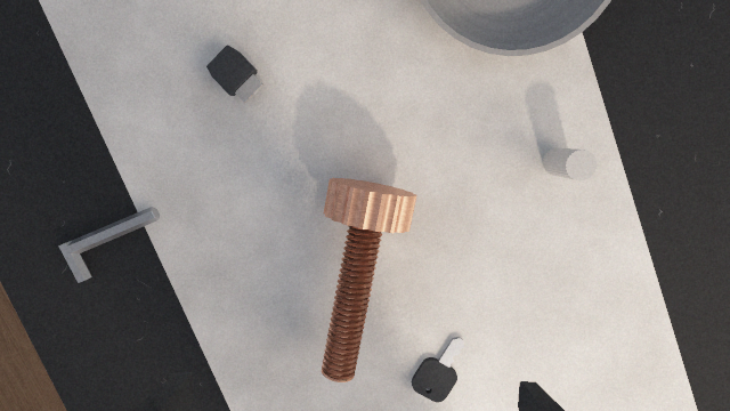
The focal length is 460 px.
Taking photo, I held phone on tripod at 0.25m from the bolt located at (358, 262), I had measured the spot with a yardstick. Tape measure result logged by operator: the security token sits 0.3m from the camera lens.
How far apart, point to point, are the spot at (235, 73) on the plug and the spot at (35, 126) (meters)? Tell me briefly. I get 0.124m.
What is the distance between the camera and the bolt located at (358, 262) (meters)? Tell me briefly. 0.25m.
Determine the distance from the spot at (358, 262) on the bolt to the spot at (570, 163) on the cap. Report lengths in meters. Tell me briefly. Straight line: 0.122m.
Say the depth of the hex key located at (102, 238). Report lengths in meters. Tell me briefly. Depth: 0.272m.
